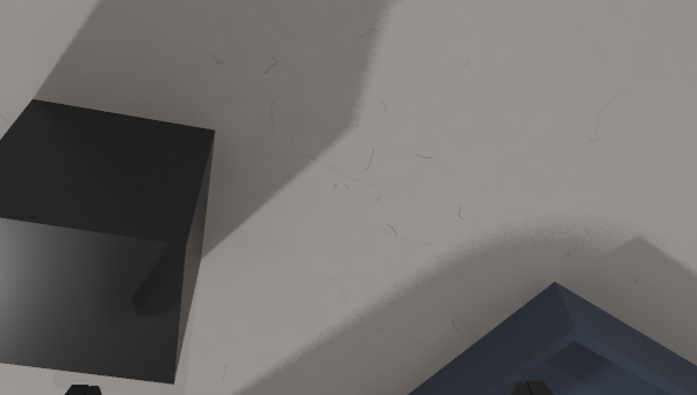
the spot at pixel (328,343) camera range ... 18.3 centimetres.
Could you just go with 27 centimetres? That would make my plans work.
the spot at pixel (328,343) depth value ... 18.3 centimetres.
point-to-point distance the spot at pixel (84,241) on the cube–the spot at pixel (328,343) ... 9.7 centimetres.
